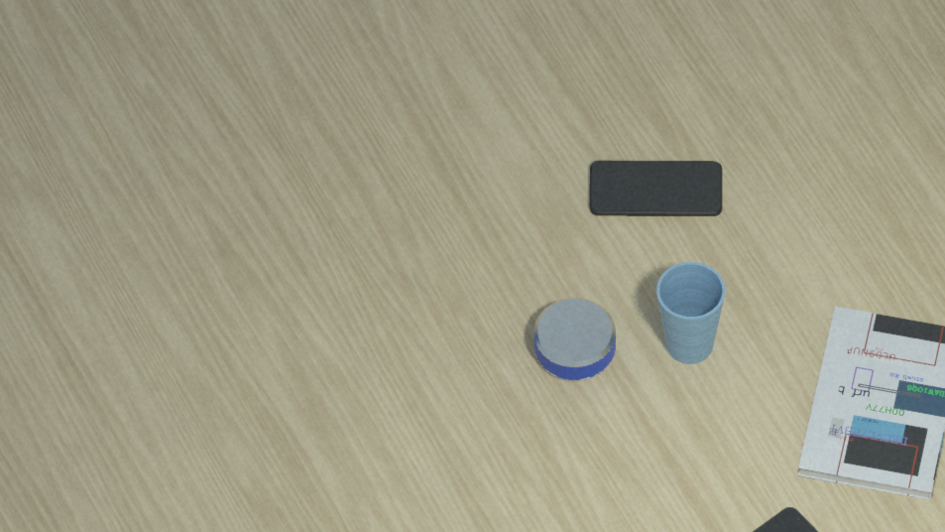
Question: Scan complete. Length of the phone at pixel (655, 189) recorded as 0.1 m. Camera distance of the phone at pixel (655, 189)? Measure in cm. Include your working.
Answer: Physical size = 10.0 cm (given)
Edges: (590, 188), (722, 188)
Size in pixels = 722 - 590 = 132 px
Focal length ≈ 4590 px
Distance from the camera = focal length · physical size / size in pixels = 4590 · 10.0 / 132 = 347.7 cm
